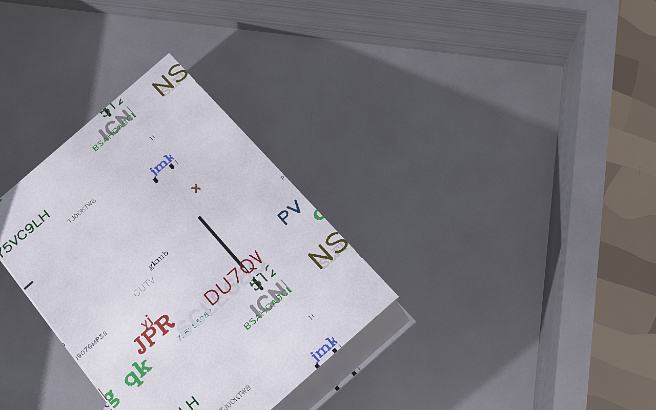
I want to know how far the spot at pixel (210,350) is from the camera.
63.5 cm
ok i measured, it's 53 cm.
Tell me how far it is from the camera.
53 cm
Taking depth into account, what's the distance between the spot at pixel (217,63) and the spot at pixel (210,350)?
14.1 cm
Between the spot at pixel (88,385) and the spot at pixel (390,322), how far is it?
13.1 cm
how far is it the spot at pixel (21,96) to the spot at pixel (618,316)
24.9 cm
